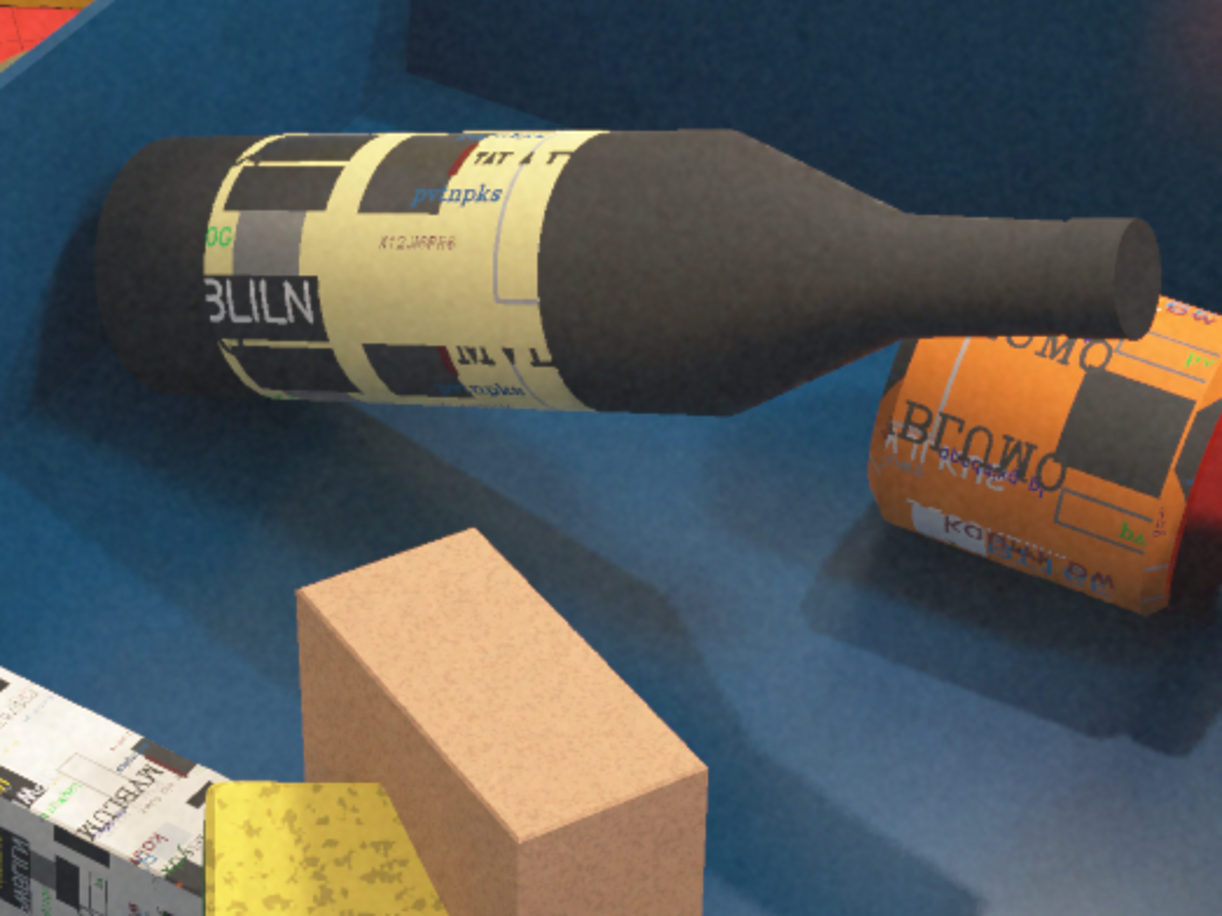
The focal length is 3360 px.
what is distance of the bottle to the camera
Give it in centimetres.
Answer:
The distance between the lens and the bottle is 87.3 cm.
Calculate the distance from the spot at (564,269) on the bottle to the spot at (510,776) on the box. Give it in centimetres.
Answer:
Taking depth into account, the spot at (564,269) on the bottle and the spot at (510,776) on the box are 20.5 cm apart.
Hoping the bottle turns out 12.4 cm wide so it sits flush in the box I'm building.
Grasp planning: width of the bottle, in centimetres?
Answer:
The bottle measures 7.4 cm across.
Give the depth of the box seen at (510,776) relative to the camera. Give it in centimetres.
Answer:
The range from the camera to the box seen at (510,776) is 70.5 cm.
